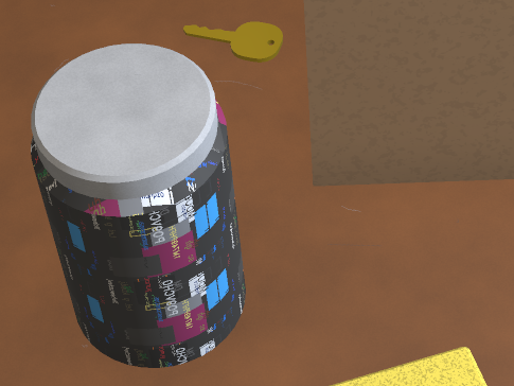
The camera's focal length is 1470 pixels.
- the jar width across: 8 cm
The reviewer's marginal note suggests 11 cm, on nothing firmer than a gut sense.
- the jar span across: 8 cm
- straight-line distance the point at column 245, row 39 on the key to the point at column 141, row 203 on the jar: 25 cm
